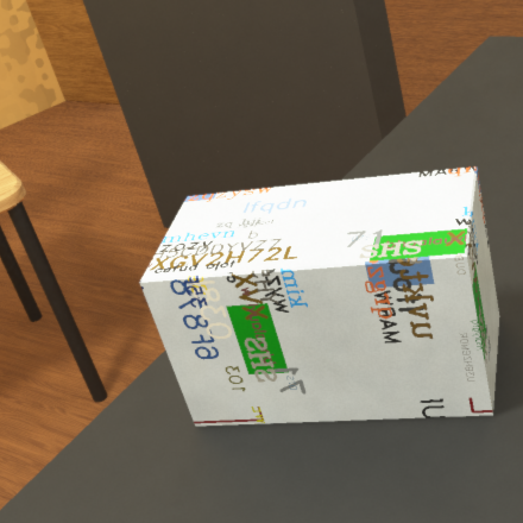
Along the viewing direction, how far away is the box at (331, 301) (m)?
approx. 0.368 m
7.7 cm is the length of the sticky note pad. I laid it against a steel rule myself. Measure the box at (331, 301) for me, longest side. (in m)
approx. 0.136 m
